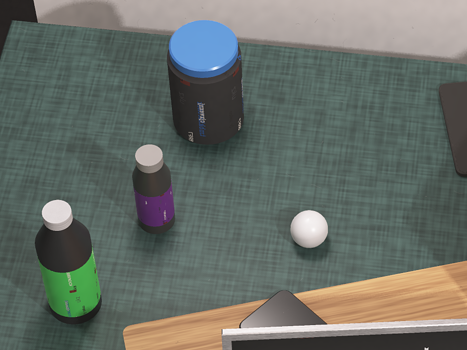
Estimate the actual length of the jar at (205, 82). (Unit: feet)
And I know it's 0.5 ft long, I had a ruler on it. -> 0.5 ft
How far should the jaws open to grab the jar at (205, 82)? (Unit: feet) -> 0.3 ft
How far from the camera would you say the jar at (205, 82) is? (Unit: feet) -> 6 ft
